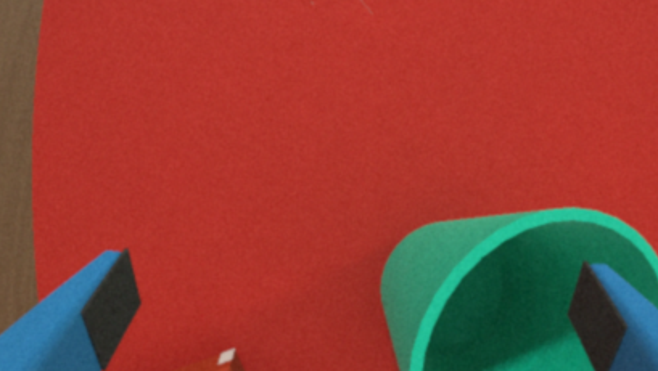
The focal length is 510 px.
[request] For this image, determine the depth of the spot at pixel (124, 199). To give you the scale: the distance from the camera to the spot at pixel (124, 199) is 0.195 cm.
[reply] It looks closer to 0.195 metres, so I'd double-check that 0.195 cm.
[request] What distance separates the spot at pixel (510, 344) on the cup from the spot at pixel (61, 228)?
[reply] ~0.188 metres
